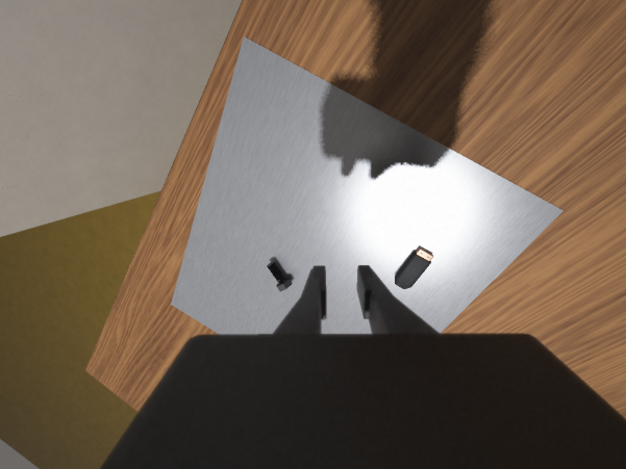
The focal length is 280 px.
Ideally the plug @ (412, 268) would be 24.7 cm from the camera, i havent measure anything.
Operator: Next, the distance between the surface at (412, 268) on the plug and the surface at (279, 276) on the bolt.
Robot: 13.6 cm.
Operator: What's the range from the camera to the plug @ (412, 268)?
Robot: 25 cm.
